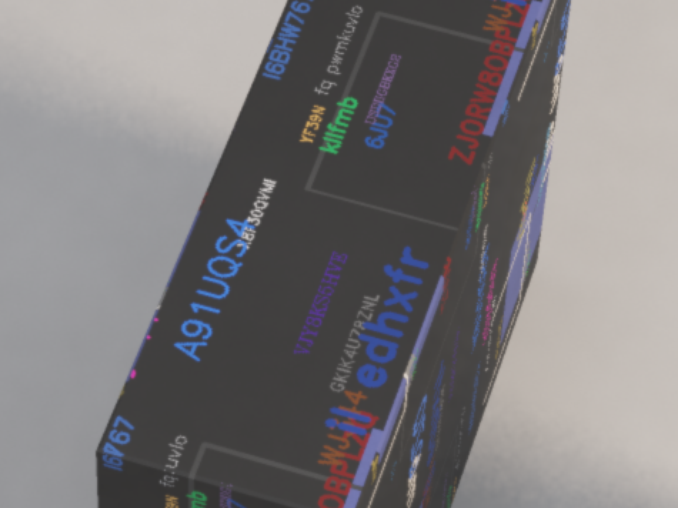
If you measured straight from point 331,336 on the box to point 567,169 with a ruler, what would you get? My estimate is 0.242 m.
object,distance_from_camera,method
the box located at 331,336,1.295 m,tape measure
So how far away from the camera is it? 1.295 m.
